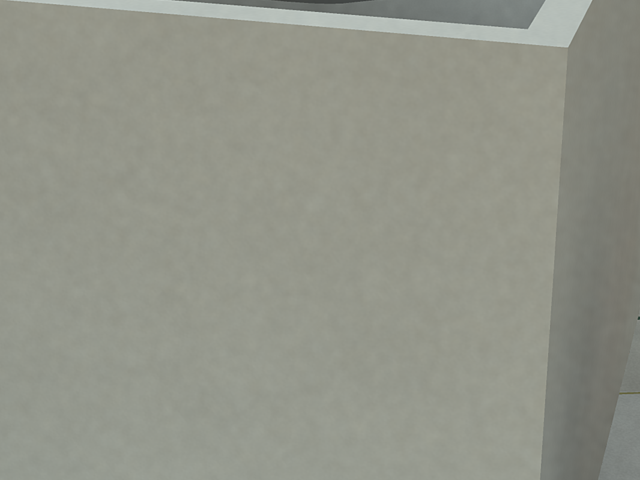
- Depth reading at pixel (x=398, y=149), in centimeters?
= 26.2
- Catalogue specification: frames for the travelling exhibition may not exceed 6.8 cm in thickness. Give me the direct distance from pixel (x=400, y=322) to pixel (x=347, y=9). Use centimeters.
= 39.5
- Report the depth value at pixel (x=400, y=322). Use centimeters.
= 27.7
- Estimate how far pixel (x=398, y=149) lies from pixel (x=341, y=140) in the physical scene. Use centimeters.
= 1.1
